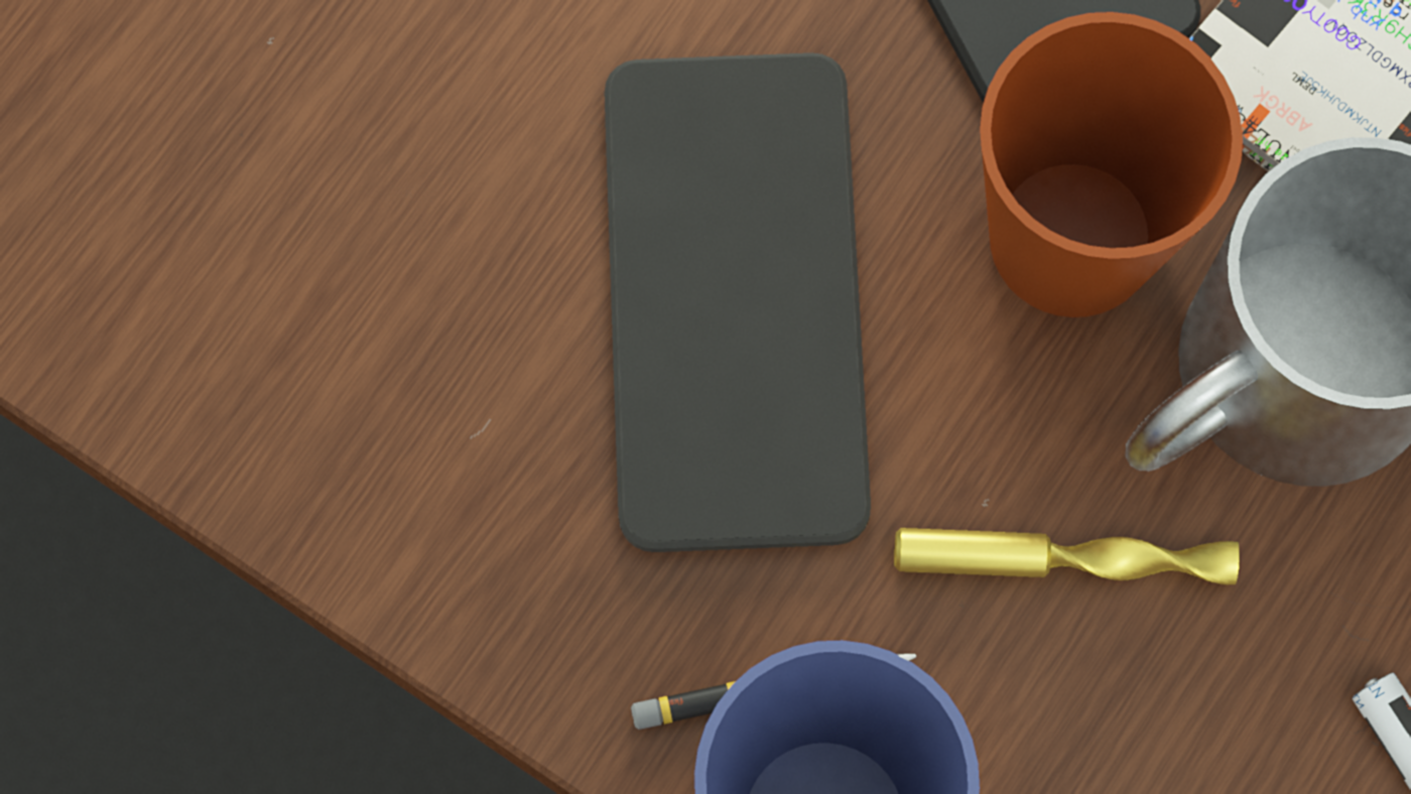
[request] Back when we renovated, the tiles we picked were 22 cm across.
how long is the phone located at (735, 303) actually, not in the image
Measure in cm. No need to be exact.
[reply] 16 cm
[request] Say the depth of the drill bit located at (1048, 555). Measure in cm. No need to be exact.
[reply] 88 cm
